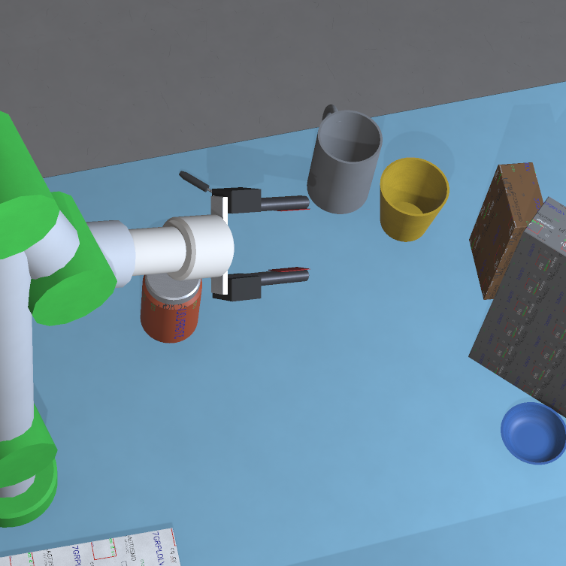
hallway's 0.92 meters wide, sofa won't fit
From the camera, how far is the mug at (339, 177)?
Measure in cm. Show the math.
Physical size: about 13.6 cm
Opposite edges: (329, 212), (357, 111)
Size in pixels = sqrt((357 - 329)^2 + (212 - 111)^2) = 105 px
Focal length: about 1640 px
Distance = focal length * physical size / size in pixels = 1640 * 13.6 / 105 = 212.4 cm
